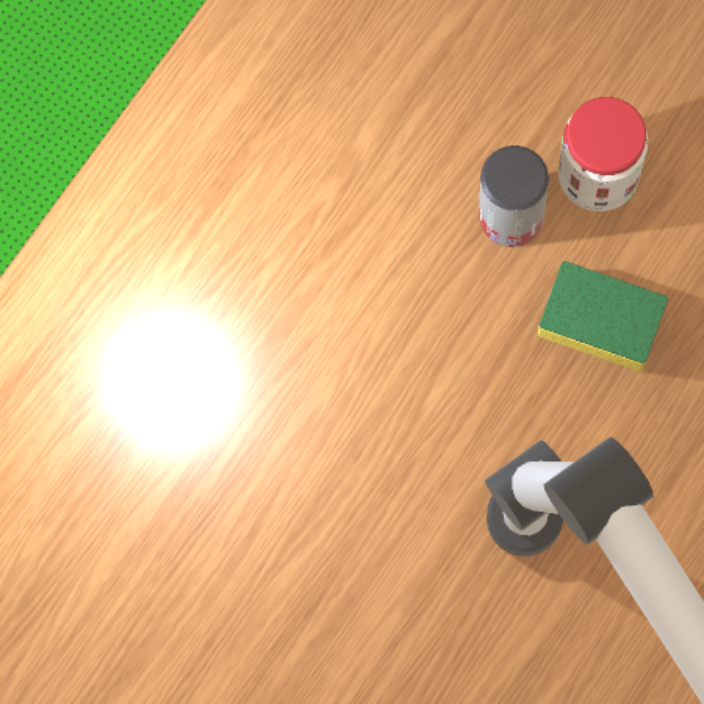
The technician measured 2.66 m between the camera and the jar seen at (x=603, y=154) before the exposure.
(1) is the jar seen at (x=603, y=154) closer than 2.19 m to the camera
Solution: No
